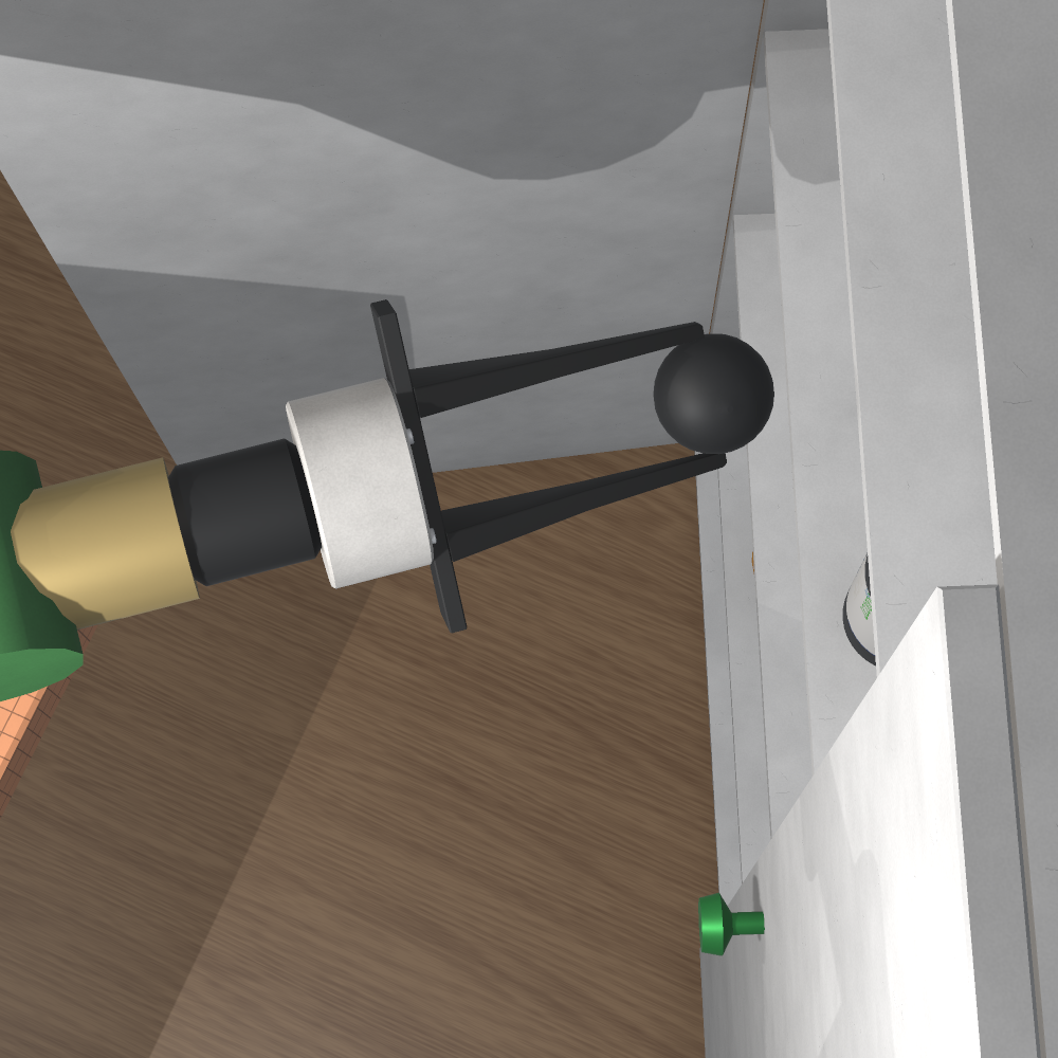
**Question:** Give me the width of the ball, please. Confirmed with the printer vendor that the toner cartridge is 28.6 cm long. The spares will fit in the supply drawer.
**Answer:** Roughly 3.9 cm.

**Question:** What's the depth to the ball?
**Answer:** Roughly 74.6 cm.

